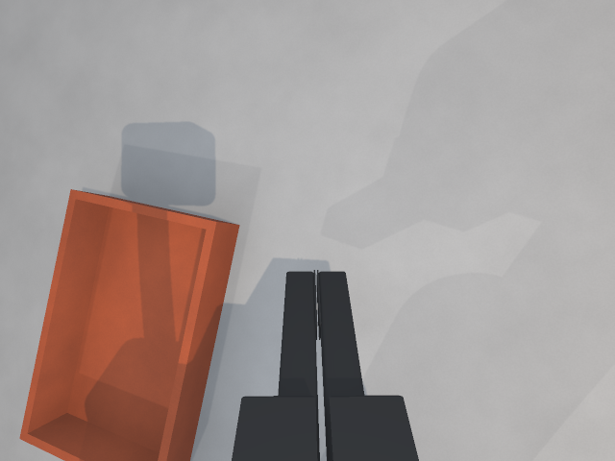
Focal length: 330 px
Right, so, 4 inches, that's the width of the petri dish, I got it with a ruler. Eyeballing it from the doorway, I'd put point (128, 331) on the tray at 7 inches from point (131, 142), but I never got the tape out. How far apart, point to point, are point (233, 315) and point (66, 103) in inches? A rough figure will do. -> About 8 inches apart.
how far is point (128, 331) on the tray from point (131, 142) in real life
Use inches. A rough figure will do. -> The distance is about 5 inches.
